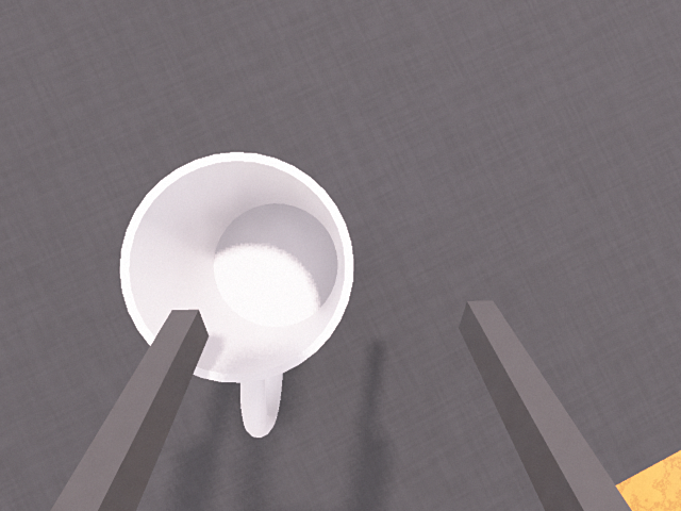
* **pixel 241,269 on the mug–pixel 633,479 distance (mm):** 1515
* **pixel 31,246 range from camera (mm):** 187
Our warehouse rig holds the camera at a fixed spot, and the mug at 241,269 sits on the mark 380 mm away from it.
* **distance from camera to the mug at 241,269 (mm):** 380
